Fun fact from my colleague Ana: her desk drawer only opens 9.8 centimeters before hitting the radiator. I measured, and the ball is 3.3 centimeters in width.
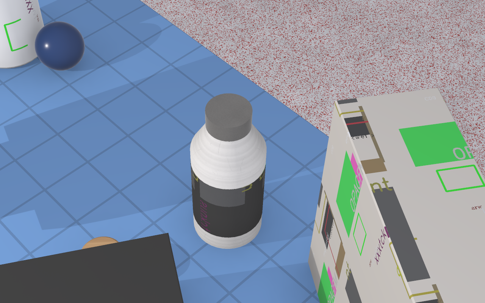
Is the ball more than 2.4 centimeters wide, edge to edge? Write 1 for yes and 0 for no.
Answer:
1
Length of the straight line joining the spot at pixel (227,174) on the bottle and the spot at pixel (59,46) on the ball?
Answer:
18.6 centimeters
